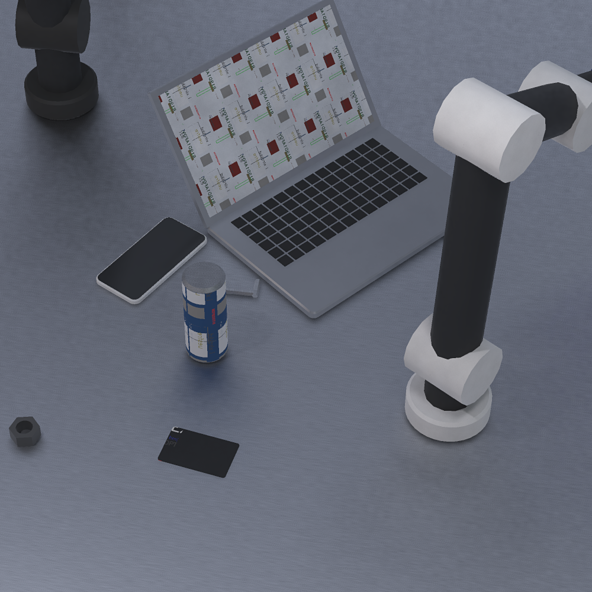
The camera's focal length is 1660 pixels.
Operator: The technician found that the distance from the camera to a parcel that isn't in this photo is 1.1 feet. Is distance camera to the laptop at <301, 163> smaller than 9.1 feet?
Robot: Yes
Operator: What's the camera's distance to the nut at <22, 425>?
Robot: Approx. 6.6 feet
